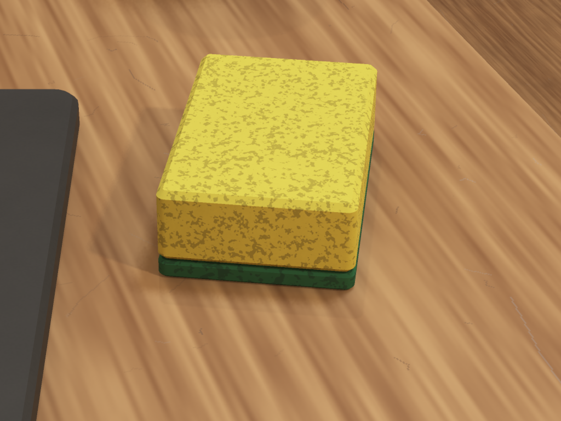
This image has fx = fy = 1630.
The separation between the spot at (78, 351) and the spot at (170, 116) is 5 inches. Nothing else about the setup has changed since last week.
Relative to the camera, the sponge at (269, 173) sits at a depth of 18 inches.
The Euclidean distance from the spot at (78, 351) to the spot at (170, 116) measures 5 inches.
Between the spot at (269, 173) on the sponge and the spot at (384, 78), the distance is 5 inches.
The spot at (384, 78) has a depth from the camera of 22 inches.
